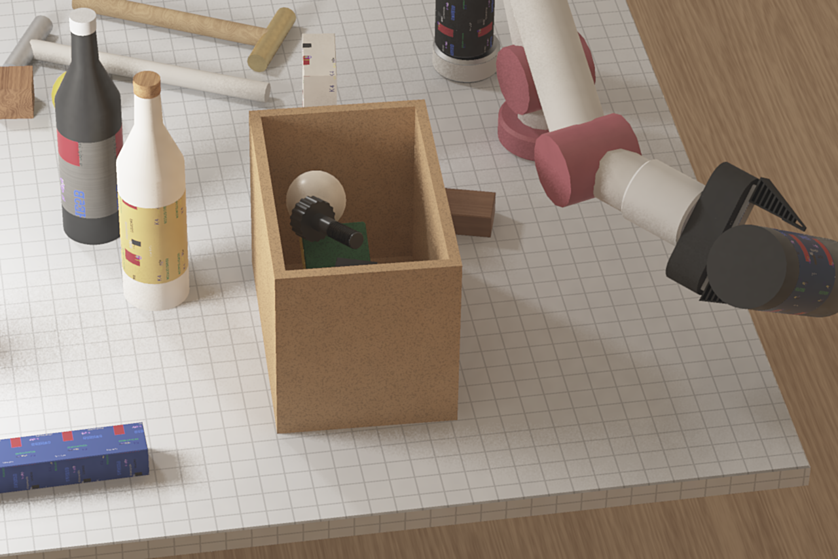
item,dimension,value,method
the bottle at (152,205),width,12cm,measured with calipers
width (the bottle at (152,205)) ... 12cm
